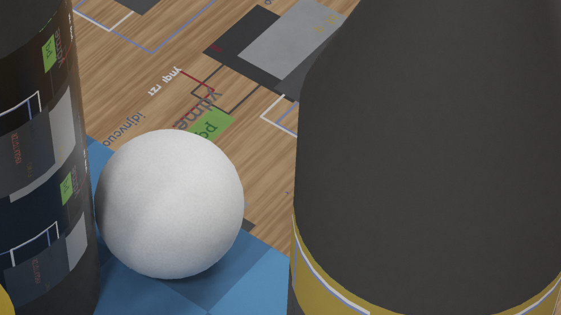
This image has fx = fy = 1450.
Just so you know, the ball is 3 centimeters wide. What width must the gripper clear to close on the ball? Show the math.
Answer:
True size = 3.0 cm (from the question)
There's nothing to calculate: the width is 3.0 cm.
